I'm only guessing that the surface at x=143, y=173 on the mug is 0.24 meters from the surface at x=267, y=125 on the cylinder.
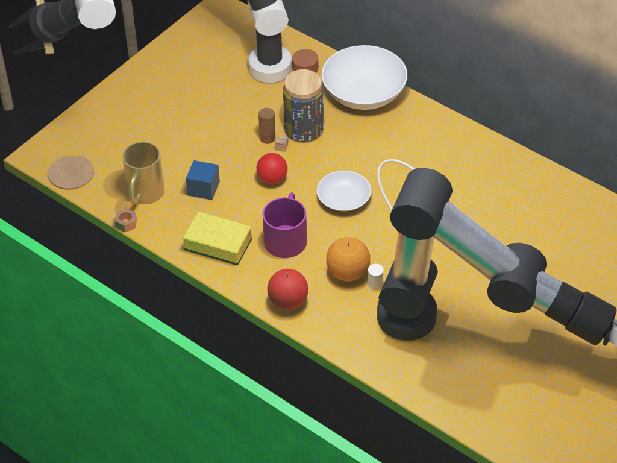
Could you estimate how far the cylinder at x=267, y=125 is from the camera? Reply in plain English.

The depth is 3.12 meters.

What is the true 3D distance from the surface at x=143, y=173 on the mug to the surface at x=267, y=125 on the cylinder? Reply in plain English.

Somewhere around 0.29 meters.

